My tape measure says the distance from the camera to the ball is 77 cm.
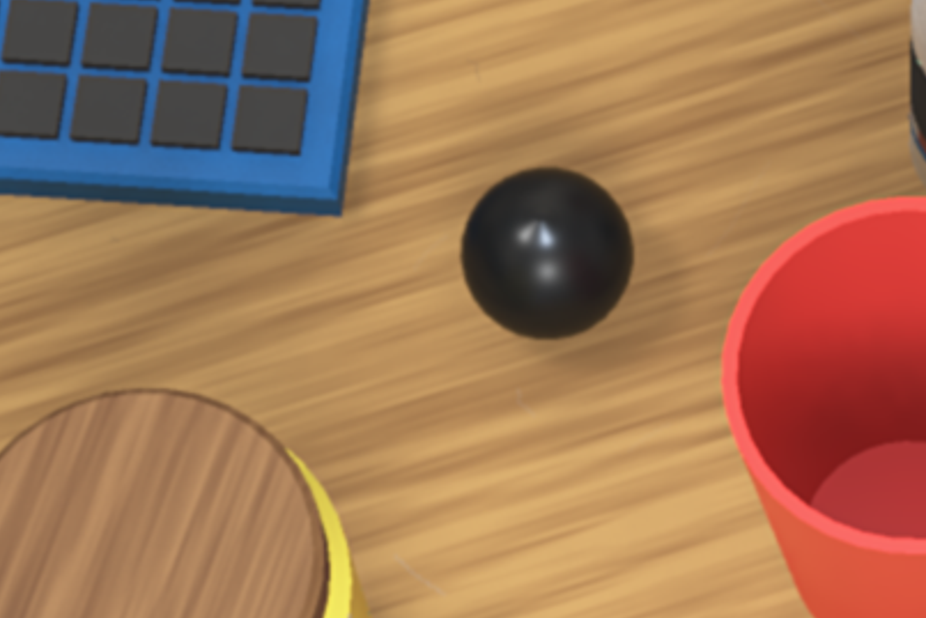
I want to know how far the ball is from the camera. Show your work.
Depth = 77.0 cm (your figure)
No estimate is needed, so the answer is 77.0 cm.
